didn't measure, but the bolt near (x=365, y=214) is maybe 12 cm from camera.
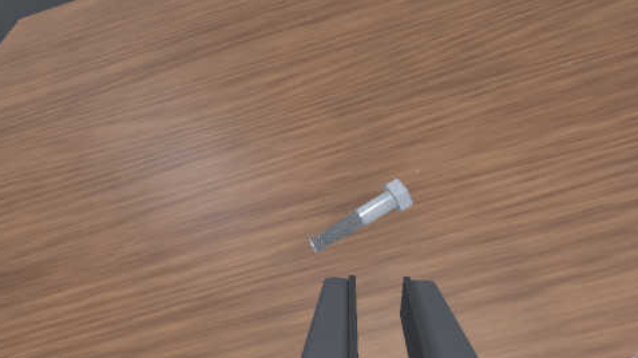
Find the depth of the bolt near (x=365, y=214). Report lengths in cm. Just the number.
13.4
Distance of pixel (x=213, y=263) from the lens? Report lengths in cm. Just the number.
15.1
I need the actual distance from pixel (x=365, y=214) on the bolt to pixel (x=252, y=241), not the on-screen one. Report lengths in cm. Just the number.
5.4
